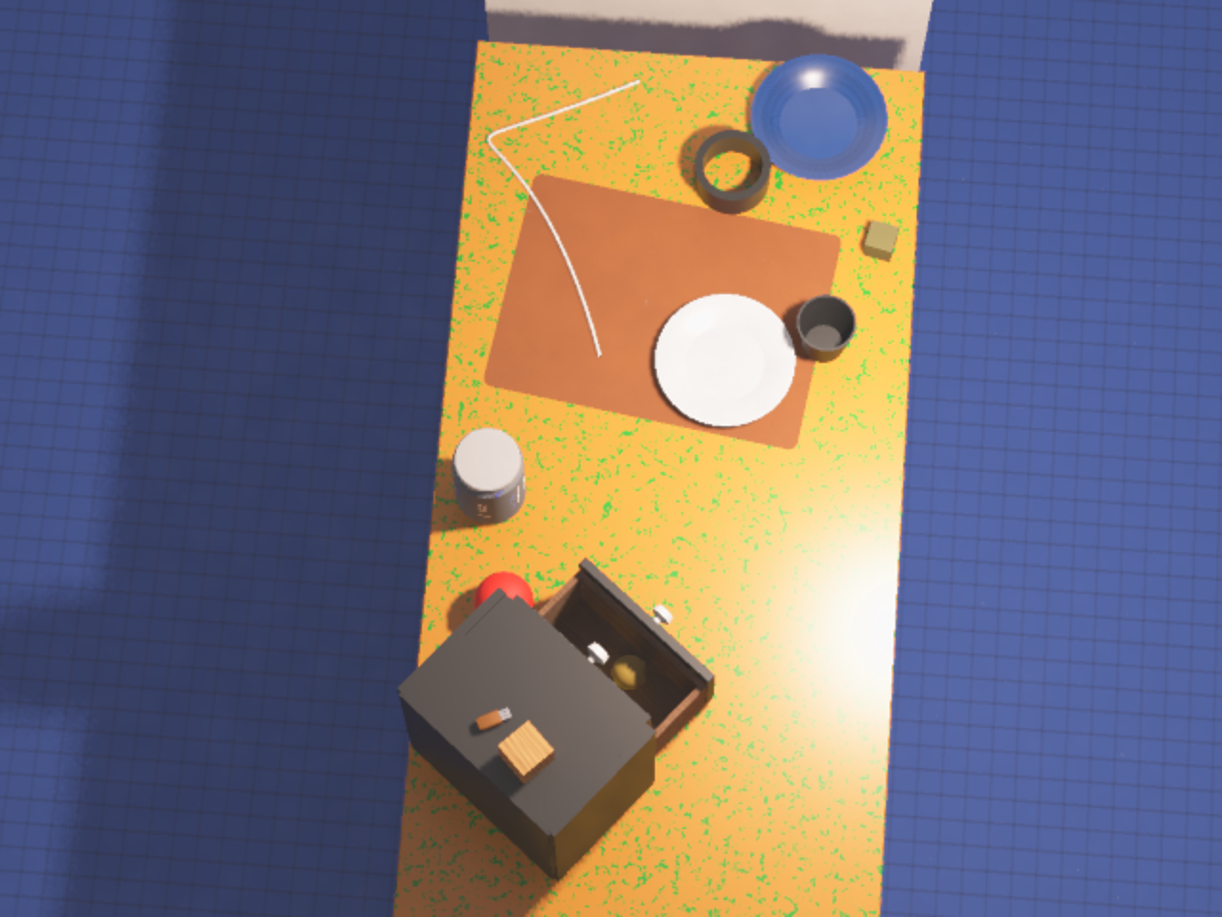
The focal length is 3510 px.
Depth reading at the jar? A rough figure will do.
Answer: Somewhere near 426 cm.
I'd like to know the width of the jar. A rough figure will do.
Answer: 9 cm wide.
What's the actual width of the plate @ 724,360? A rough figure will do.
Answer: Around 17 cm across.
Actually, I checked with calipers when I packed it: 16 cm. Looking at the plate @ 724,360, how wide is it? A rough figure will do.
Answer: 16 cm wide.
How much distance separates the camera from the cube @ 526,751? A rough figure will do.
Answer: It's 366 cm away.
